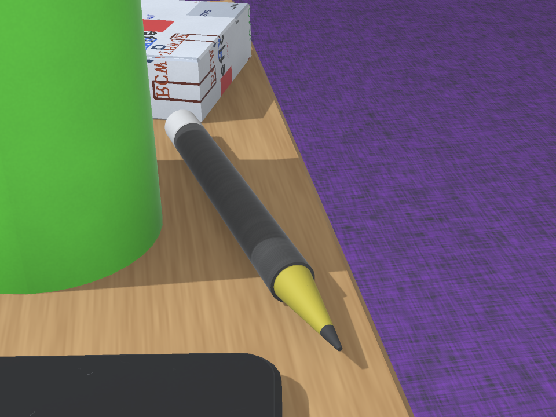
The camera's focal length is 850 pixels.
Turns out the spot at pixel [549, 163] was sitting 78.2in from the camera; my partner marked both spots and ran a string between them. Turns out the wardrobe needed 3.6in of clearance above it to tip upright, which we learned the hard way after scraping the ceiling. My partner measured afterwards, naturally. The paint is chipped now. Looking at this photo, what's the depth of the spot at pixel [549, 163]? 78.2in
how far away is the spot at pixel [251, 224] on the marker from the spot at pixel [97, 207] 1.7in
